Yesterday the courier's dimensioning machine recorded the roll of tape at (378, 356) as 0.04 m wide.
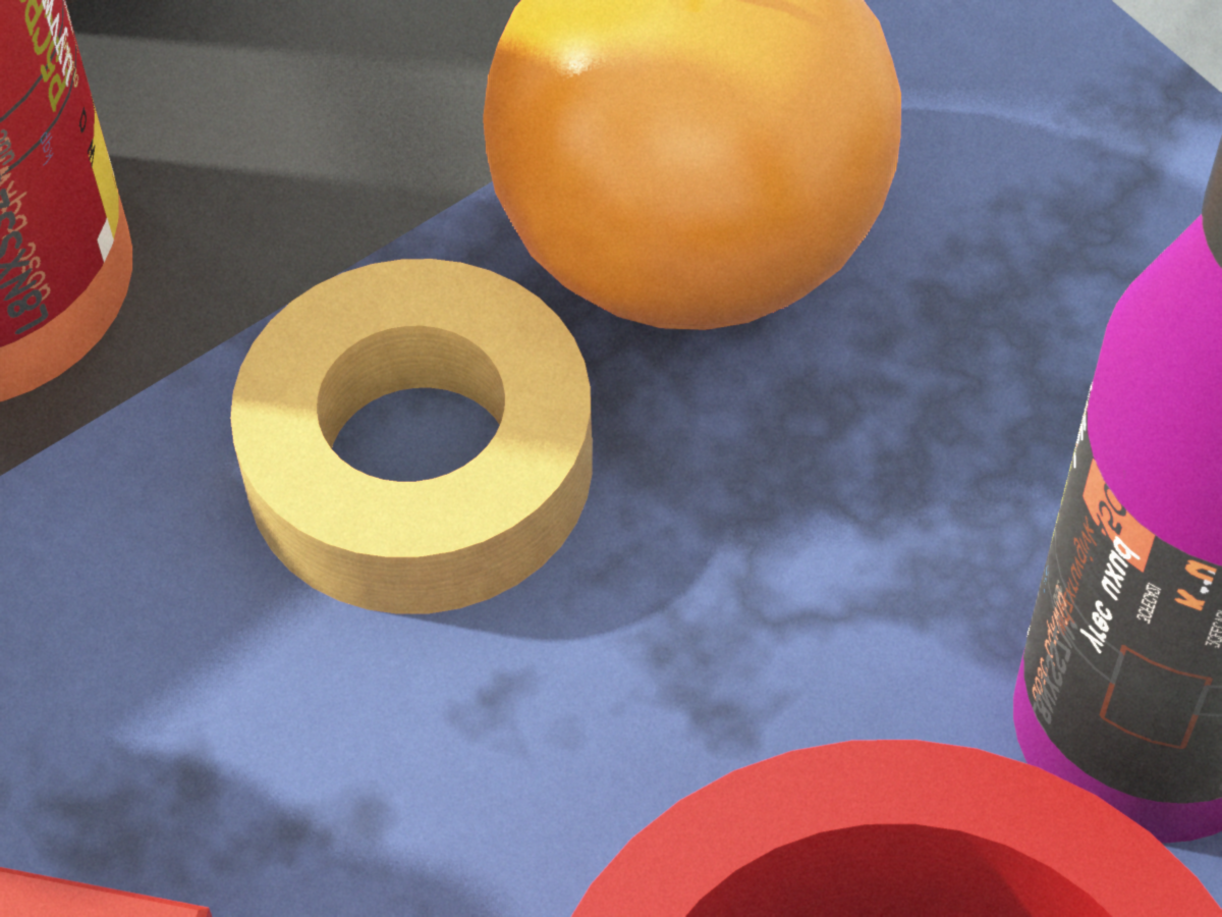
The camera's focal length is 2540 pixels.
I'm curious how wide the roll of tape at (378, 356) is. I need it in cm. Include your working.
Real size ≈ 4.0 cm (as stated)
There's nothing to calculate: the width is 4.0 cm.
